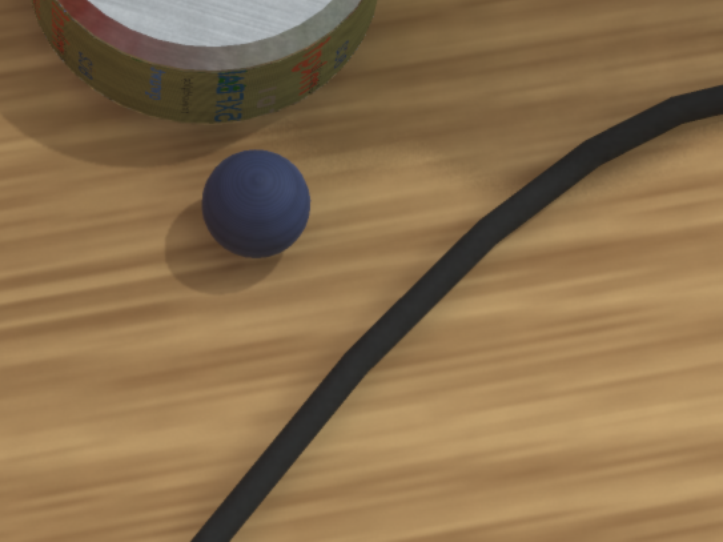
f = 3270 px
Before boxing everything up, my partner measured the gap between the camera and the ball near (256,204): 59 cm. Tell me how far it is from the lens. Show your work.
Depth: about 59.0 cm (as stated)
So the depth is 59.0 cm.
